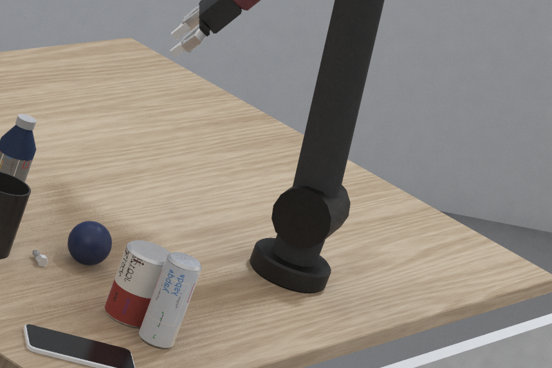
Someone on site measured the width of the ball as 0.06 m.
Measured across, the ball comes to 0.06 m.
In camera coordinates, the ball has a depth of 3.94 m.
